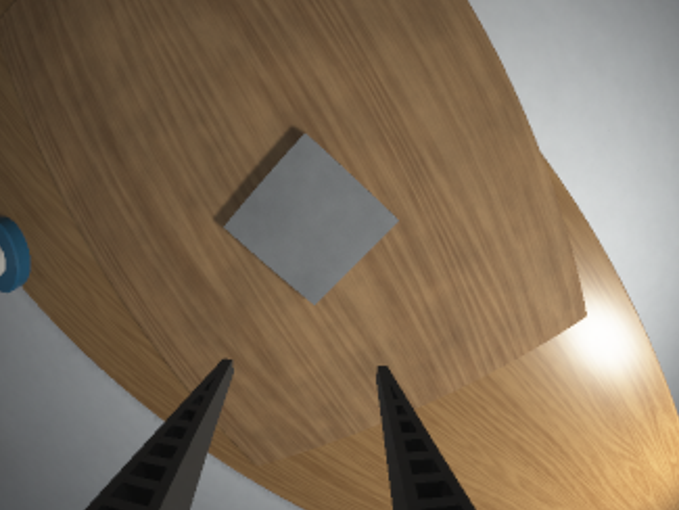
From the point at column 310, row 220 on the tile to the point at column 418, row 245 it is 4 inches.
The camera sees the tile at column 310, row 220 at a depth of 12 inches.
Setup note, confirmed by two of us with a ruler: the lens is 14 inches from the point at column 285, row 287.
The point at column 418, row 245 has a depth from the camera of 14 inches.
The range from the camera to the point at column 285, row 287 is 14 inches.
